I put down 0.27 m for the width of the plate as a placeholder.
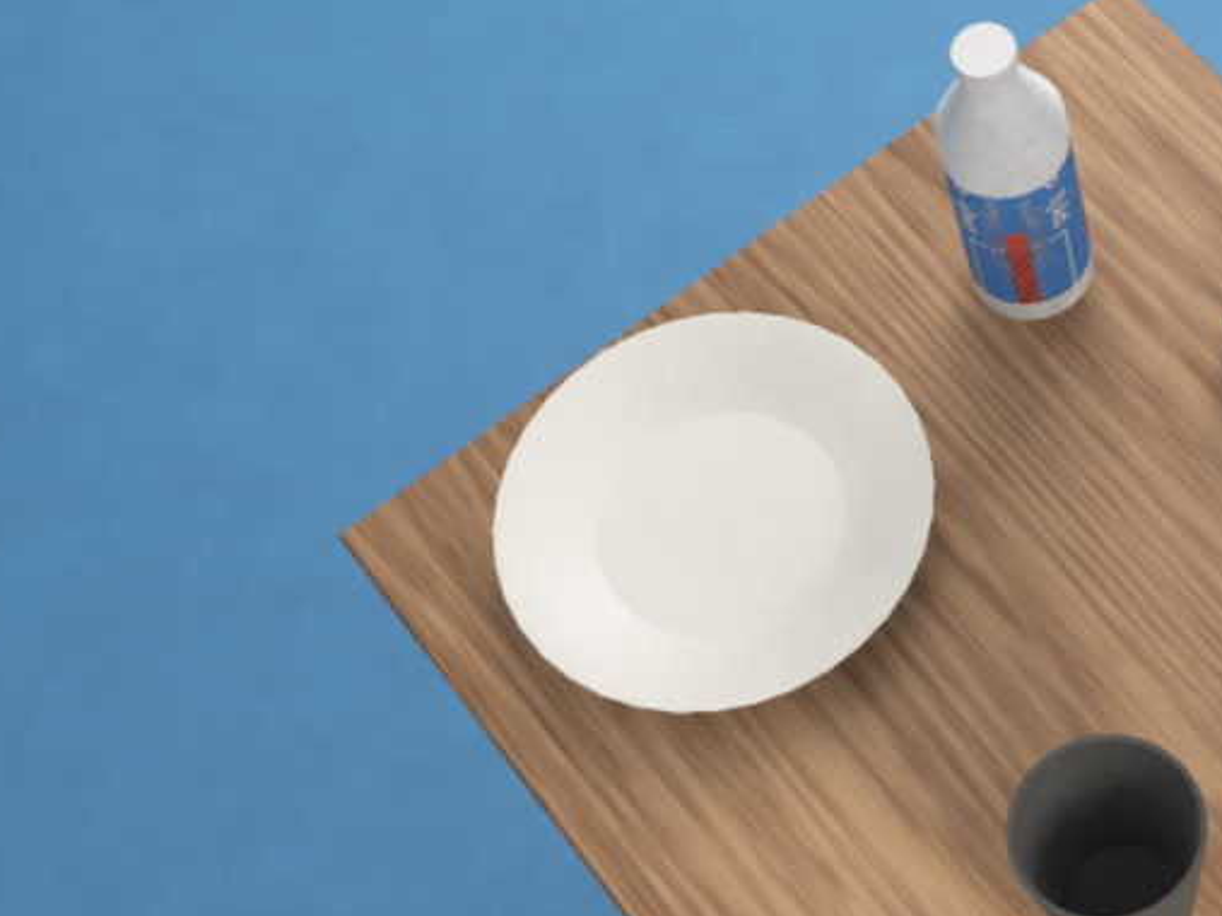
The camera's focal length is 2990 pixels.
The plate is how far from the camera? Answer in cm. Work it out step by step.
Physical size ≈ 21.6 cm
Edges: (497, 512), (931, 512)
Size in pixels = 931 − 497 = 434 px
Distance from the camera = focal length × physical size / size in pixels = 2990 × 21.6 / 434 = 148.8 cm
